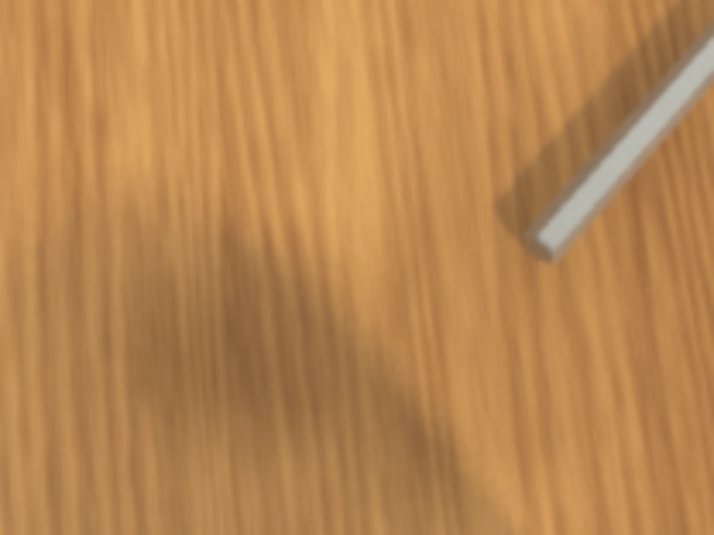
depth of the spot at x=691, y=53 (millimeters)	274
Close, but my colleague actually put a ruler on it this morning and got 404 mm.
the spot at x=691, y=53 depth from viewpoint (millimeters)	404
